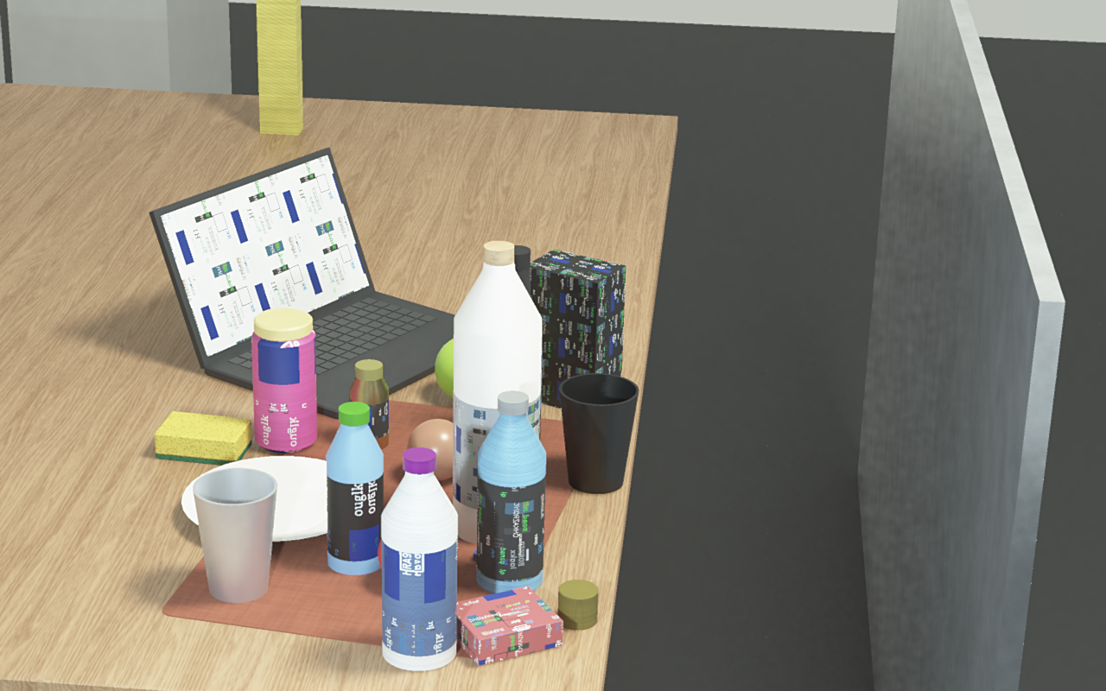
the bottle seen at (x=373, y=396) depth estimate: 246 centimeters
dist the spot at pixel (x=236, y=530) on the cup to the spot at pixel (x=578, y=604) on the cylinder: 33 centimeters
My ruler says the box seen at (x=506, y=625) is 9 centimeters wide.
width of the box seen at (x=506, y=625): 9 centimeters
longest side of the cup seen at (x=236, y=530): 12 centimeters
